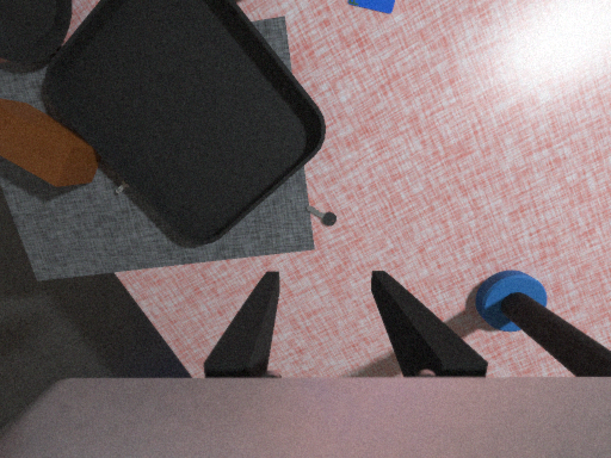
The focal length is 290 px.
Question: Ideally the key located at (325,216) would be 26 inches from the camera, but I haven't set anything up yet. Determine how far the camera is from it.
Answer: 15.9 inches

